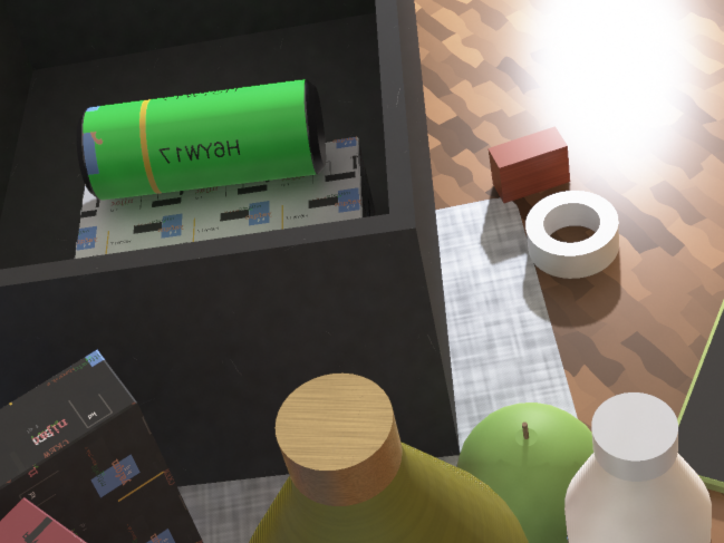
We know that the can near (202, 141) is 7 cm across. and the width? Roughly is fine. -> 7 cm
